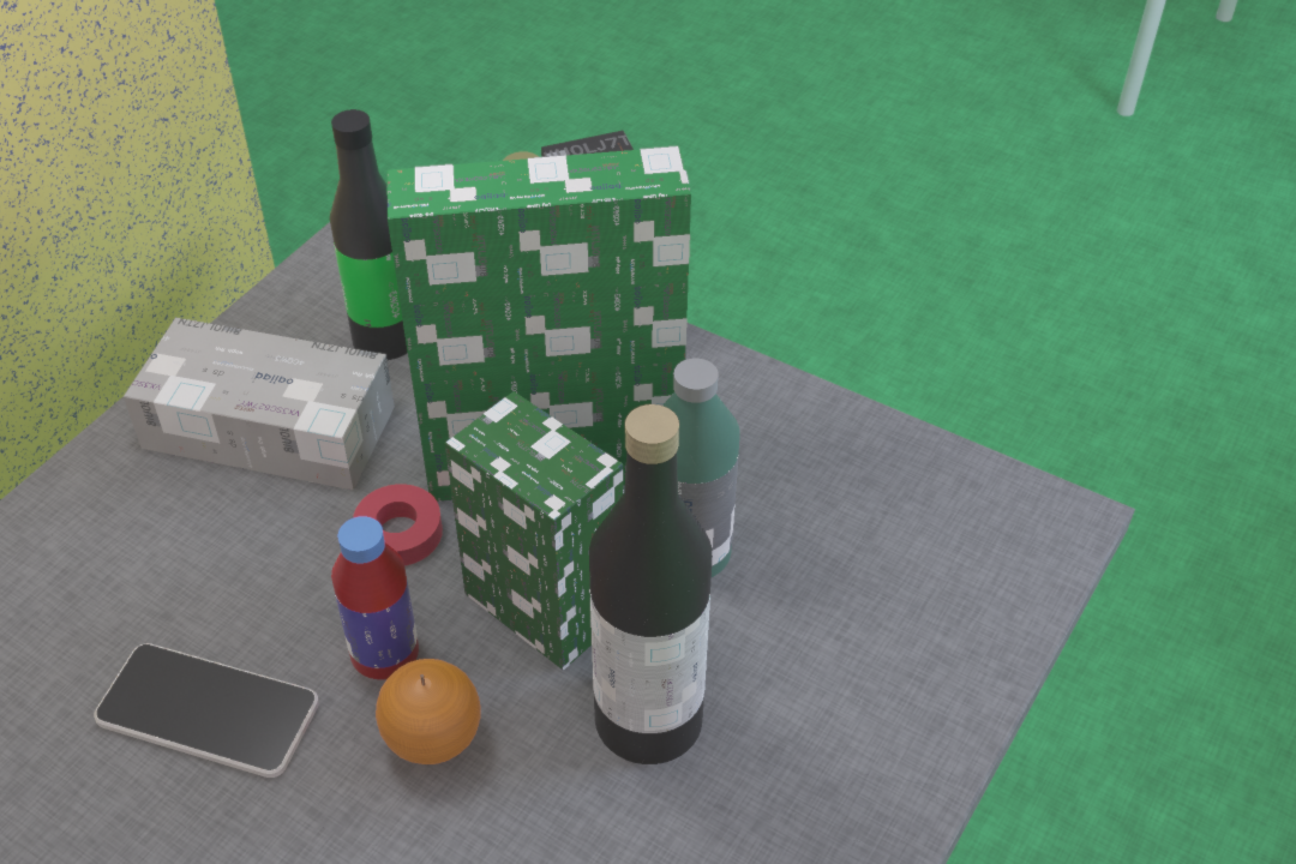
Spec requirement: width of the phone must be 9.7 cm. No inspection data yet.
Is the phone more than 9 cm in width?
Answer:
No
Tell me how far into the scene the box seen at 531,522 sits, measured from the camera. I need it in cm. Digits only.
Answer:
100.4
